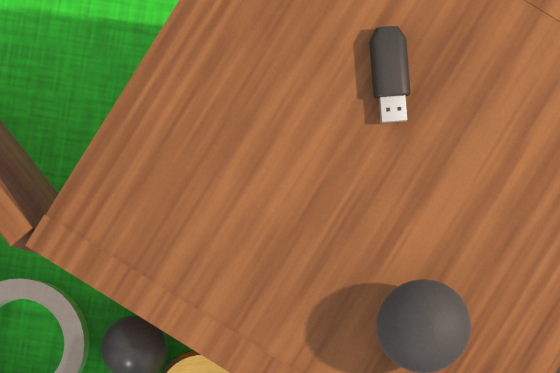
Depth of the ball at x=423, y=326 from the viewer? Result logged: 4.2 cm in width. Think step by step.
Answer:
Physical size: about 4.2 cm (as stated)
Endpoints: (390, 359), (456, 293)
Apparent size = sqrt((456 - 390)^2 + (359 - 293)^2) = 93 px
Focal length: about 1260 px
Distance = focal length * physical size / apparent size = 1260 * 4.2 / 93 = 56.9 cm
